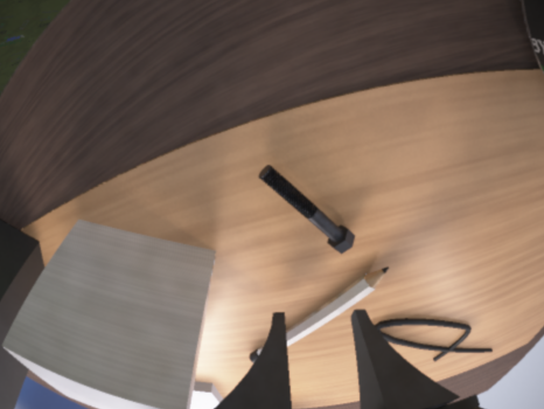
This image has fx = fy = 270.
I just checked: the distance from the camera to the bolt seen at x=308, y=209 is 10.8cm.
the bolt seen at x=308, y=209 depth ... 10.8cm
